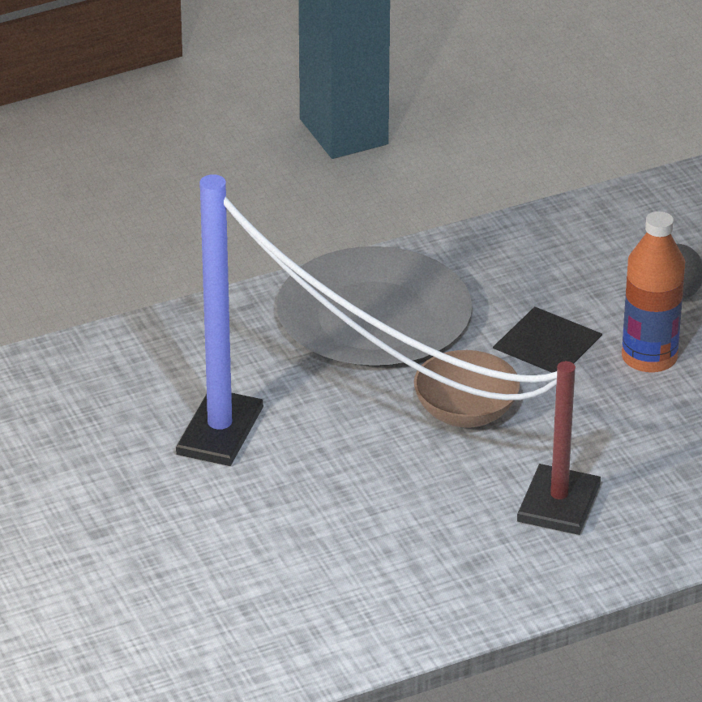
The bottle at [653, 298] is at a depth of 3.63 m.
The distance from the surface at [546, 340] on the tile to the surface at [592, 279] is 0.13 m.
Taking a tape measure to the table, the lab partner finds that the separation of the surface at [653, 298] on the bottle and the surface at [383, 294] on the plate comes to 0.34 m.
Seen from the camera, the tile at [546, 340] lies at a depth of 3.7 m.
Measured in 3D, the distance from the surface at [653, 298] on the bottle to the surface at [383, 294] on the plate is 0.34 m.
